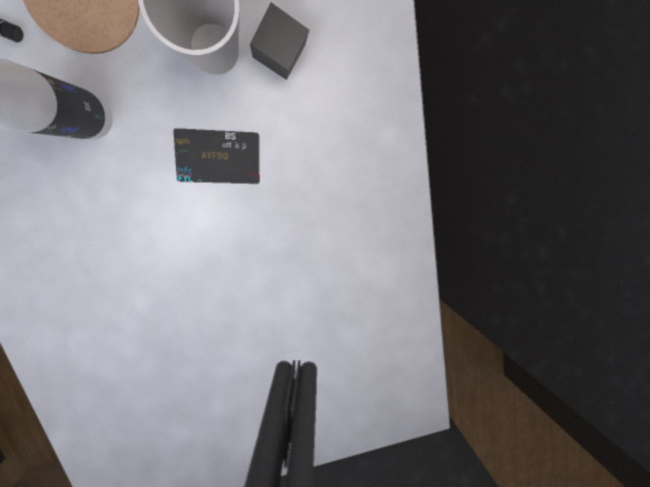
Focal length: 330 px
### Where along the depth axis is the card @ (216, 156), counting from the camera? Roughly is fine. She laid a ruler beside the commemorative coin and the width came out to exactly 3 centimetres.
Roughly 34 centimetres.

